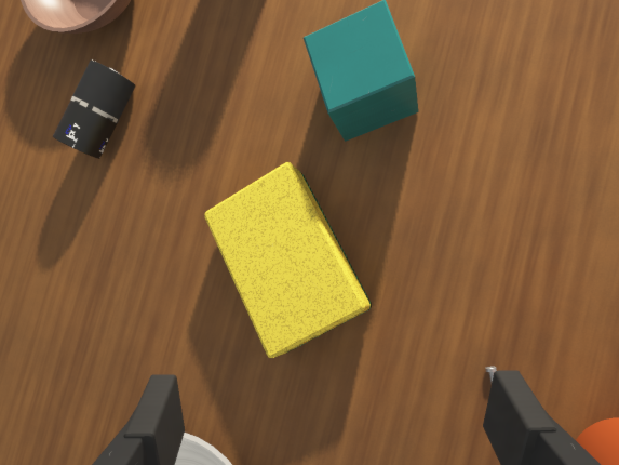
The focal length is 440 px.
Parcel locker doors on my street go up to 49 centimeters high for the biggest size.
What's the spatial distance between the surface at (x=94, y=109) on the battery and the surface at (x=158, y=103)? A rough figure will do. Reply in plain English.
I'd say 4 centimeters.
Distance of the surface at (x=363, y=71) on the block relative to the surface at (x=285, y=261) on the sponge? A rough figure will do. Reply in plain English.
They're about 11 centimeters apart.
